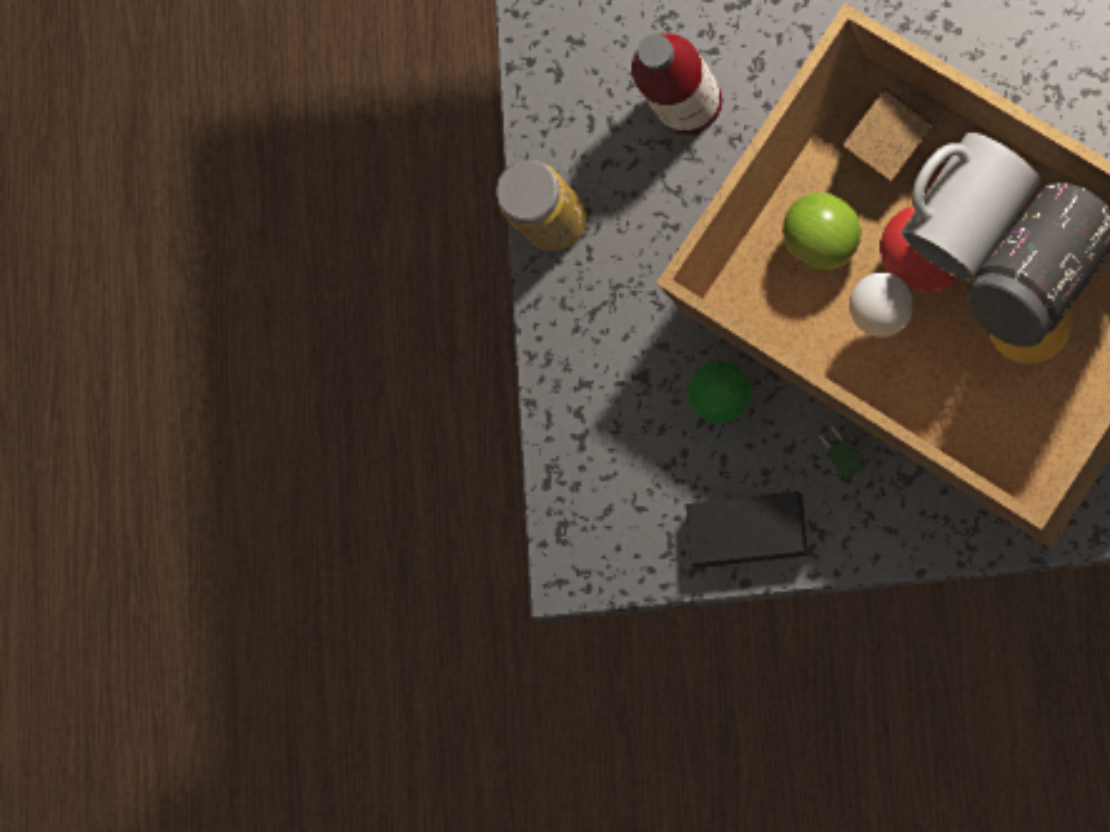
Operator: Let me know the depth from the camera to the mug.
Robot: approximately 2.47 metres
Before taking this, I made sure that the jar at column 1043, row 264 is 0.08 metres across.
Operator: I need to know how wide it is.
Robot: 0.08 metres
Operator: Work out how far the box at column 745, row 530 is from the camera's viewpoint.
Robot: approximately 2.53 metres
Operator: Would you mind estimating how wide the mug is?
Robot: approximately 0.09 metres
